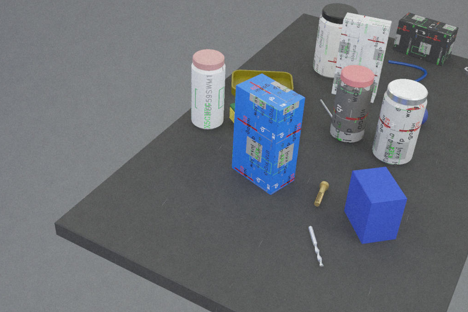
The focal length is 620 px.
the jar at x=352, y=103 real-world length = 0.146 m.
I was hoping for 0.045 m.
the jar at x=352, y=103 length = 0.146 m.
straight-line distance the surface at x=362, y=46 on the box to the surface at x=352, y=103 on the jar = 0.173 m.
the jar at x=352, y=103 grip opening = 0.063 m.
